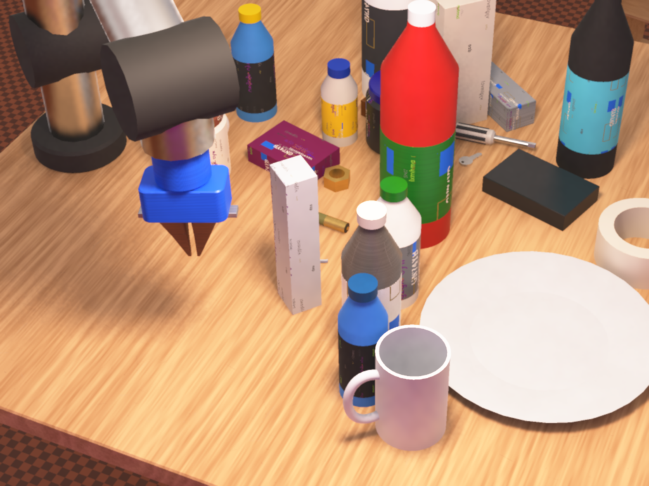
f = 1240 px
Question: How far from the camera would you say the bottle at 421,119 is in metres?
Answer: 1.38 meters

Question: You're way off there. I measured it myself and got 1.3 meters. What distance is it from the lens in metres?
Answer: 1.3 meters

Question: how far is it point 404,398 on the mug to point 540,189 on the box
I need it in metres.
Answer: 0.41 meters

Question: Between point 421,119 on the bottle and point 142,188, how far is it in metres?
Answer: 0.32 meters

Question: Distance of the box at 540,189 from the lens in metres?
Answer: 1.46 meters

